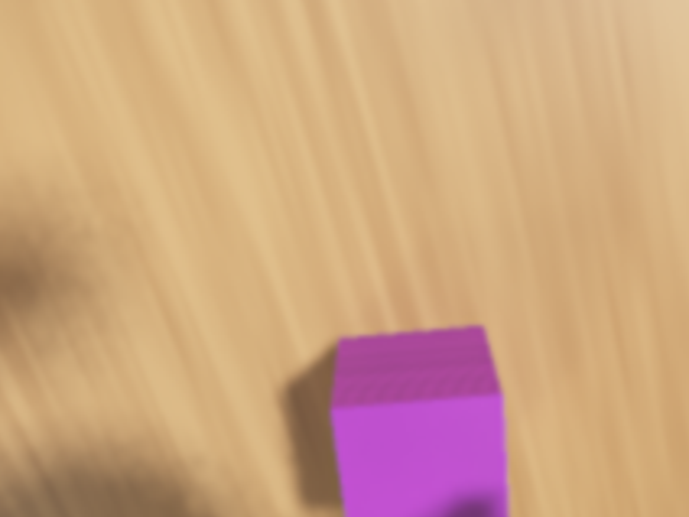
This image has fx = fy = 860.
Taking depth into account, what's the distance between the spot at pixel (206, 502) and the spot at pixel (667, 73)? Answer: Just about 13.5 centimetres.
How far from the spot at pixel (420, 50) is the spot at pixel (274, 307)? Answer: ~6 centimetres
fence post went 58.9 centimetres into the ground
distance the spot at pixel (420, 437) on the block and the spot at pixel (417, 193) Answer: Roughly 4.8 centimetres.
